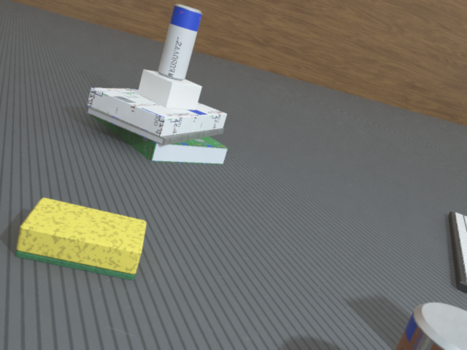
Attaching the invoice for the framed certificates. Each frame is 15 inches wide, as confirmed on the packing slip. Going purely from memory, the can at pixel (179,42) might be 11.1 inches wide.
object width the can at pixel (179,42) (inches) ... 2
